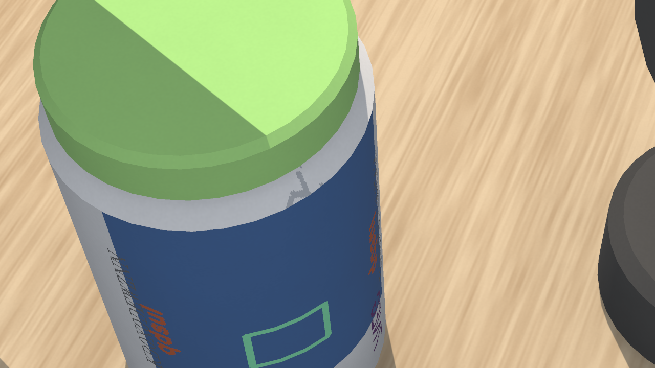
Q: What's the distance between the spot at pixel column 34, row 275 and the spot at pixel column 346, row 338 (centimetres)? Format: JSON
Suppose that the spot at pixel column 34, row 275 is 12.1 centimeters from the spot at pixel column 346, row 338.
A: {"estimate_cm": 12.1}
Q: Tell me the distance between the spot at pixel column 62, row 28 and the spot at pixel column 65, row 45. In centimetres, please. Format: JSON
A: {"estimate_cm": 0.5}
